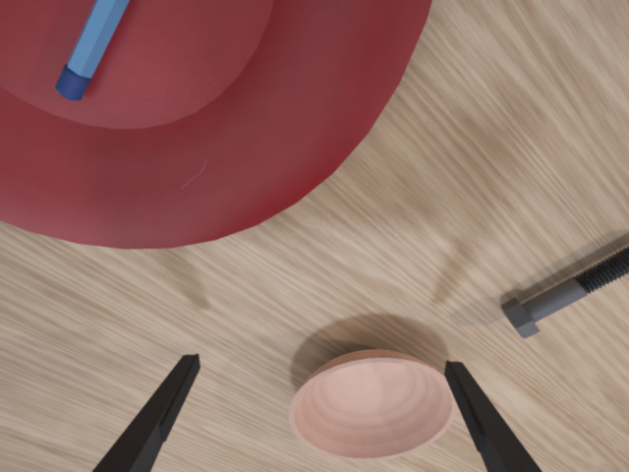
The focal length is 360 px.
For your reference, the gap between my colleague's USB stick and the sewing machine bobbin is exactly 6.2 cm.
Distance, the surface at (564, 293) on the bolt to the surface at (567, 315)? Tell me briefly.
approx 3 cm
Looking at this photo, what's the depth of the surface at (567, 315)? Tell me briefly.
The depth is 18.2 cm.
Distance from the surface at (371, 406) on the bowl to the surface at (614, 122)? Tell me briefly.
Roughly 17.8 cm.
